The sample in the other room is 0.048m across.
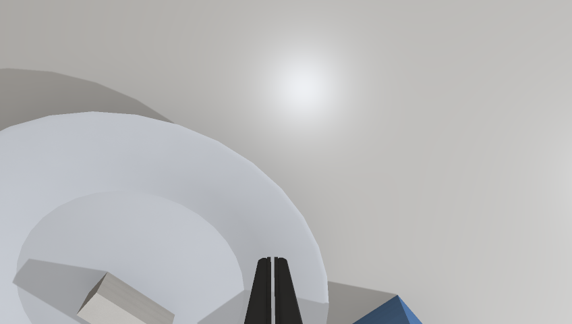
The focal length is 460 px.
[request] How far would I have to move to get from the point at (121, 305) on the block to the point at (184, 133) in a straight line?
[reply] 0.114m
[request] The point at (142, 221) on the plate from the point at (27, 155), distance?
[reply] 0.07m
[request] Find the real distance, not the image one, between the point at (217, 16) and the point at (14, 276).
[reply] 0.199m
